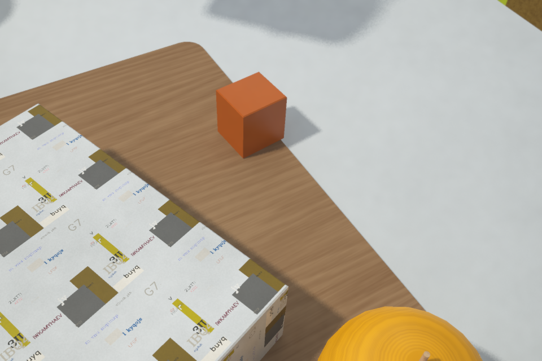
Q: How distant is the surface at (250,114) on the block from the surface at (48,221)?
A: It's about 146 mm.
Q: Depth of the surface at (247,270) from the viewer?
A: Around 276 mm.
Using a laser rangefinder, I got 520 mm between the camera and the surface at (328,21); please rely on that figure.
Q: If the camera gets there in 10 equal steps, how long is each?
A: It works out to 52 mm.
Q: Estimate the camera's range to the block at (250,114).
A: 371 mm from the camera.
